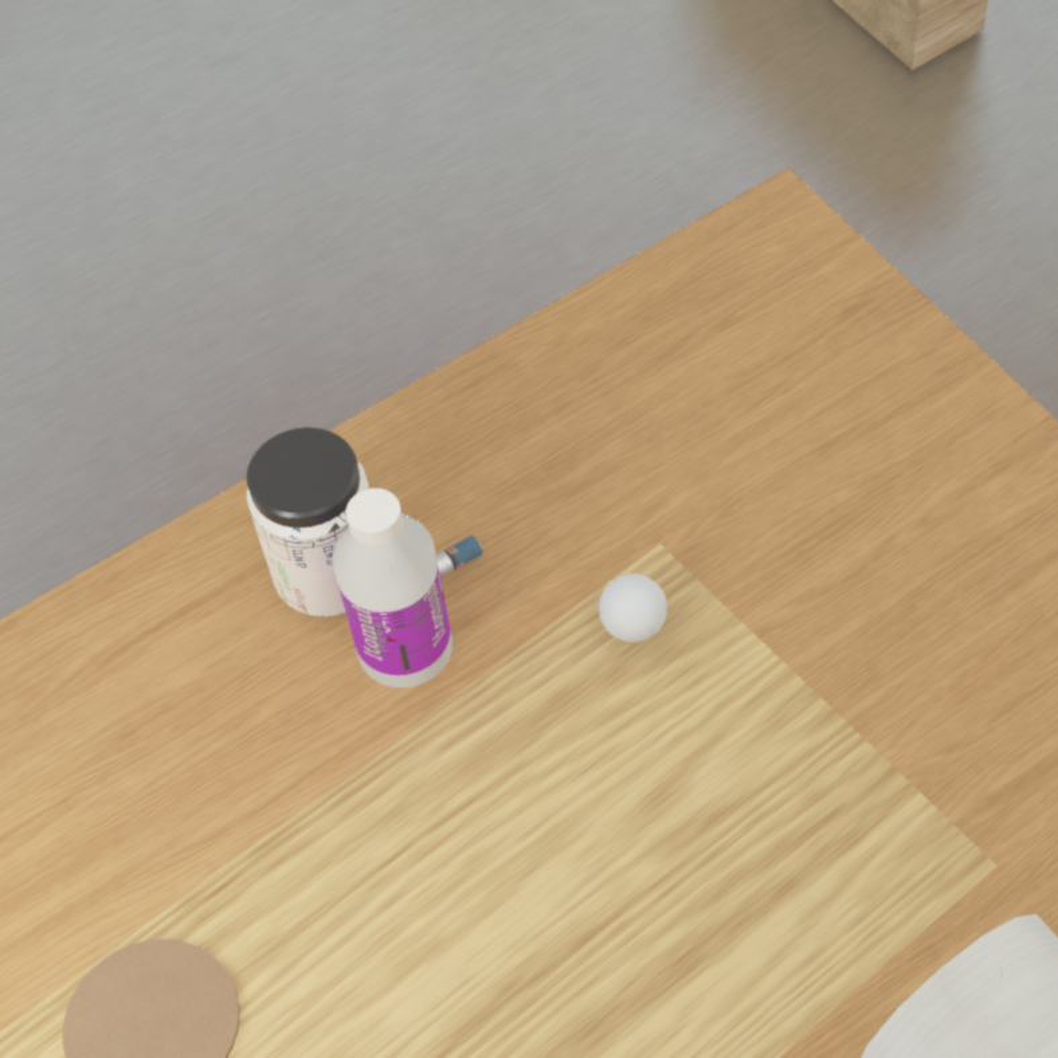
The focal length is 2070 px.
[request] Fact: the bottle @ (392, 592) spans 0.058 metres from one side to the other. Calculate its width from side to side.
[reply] 0.058 metres.
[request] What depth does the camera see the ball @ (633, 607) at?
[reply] About 1.267 metres.
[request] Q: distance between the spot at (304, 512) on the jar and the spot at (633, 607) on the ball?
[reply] About 0.207 metres.
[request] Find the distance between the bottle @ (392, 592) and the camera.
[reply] About 1.194 metres.
